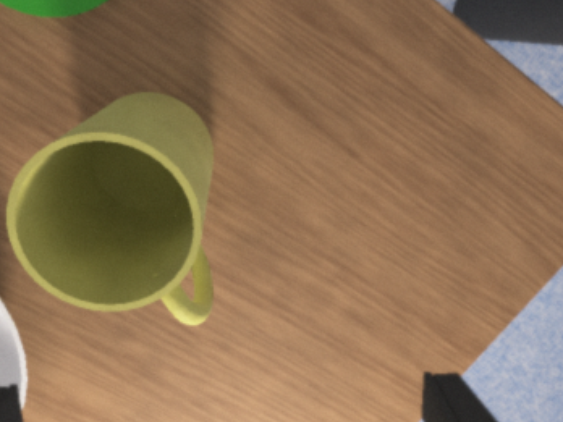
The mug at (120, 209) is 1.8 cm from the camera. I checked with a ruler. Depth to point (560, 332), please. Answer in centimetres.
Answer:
approximately 114.4 cm
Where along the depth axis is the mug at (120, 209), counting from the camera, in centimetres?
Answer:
Roughly 30.4 cm. The 1.8 cm figure must have the wrong number or unit.
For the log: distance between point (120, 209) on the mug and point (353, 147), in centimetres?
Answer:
approximately 13.8 cm
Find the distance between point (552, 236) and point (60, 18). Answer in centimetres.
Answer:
approximately 31.8 cm
